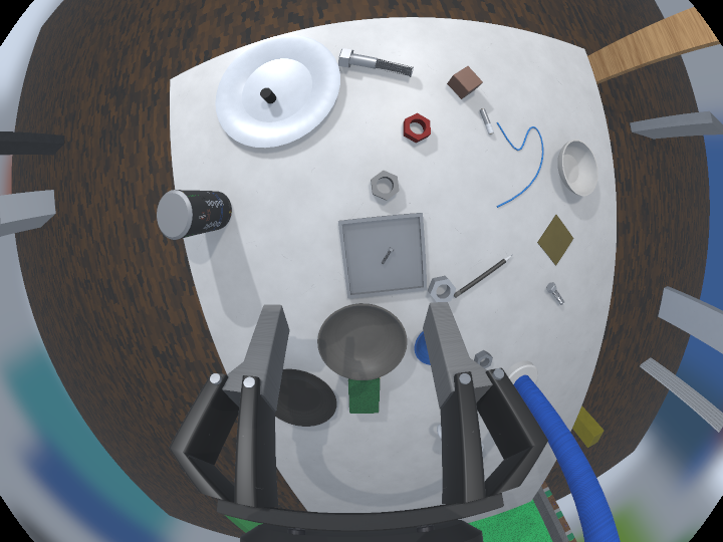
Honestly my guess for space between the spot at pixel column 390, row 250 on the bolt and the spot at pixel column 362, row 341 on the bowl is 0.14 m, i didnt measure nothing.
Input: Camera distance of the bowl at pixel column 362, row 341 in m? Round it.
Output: 0.45
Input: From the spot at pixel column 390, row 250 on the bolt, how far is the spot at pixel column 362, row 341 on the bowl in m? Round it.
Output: 0.17
